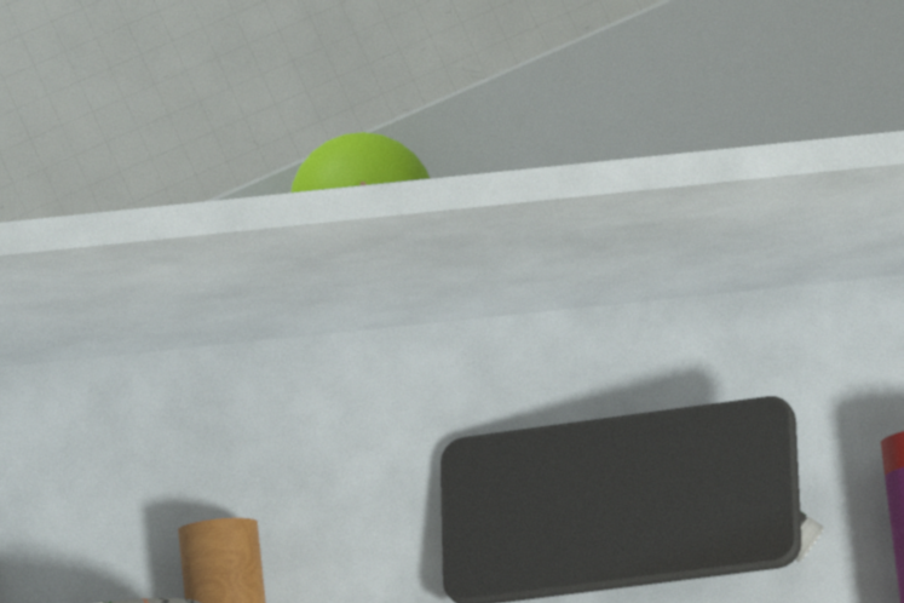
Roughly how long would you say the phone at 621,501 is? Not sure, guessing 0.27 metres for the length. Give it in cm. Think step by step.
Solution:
Distance from the camera: about 225.0 cm
Edges: (441, 523), (798, 479)
Apparent size = sqrt((798 - 441)^2 + (523 - 479)^2) = 360 px
Focal length: about 5370 px
Real size = distance from the camera * apparent size / focal length = 225.0 * 360 / 5370 = 15.1 cm
